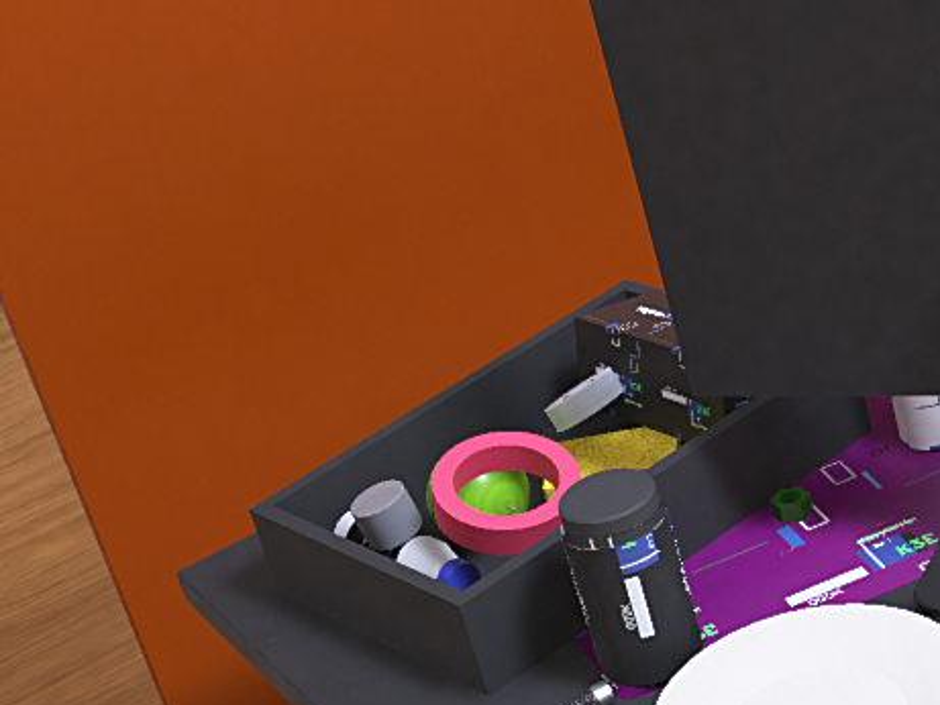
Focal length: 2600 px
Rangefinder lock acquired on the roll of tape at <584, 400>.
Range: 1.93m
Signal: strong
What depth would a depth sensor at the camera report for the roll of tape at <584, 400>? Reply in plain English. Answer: The camera is 1.93m from the roll of tape at <584, 400>.
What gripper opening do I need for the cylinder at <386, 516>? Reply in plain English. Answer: 0.04m
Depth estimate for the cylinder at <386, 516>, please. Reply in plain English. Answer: That's 1.86m.
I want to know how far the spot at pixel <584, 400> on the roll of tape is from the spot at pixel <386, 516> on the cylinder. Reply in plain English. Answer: It comes to 0.18m.
